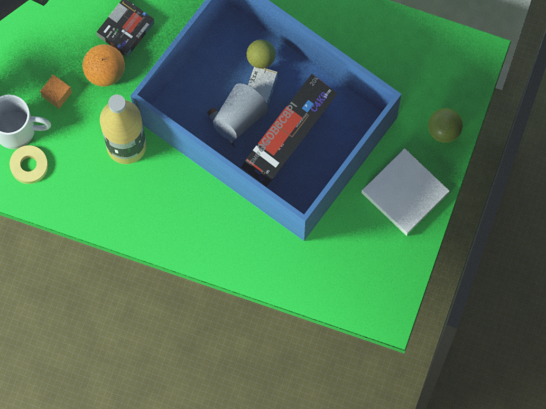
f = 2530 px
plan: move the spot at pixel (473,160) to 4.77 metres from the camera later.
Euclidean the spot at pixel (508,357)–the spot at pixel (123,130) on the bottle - 1.26 metres
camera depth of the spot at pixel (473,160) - 5.58 metres
